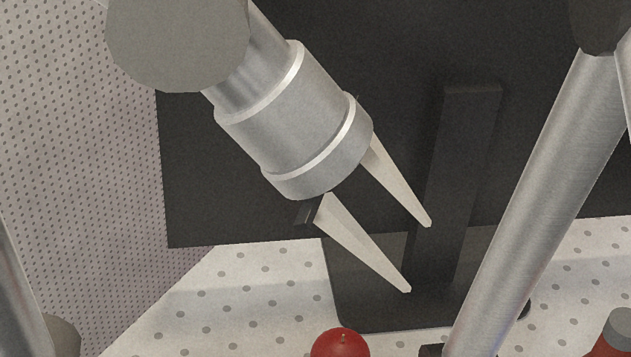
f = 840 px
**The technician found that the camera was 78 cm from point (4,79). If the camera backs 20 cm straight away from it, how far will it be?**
That comes to 98 cm.

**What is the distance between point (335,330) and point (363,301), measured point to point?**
Straight line: 7.6 cm.

